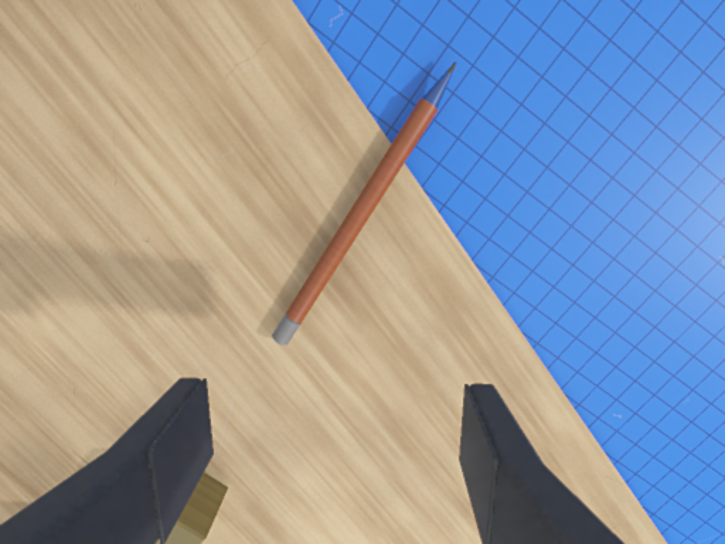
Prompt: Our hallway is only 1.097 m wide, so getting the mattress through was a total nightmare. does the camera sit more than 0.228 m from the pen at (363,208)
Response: no

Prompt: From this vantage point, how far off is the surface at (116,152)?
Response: approx. 0.177 m

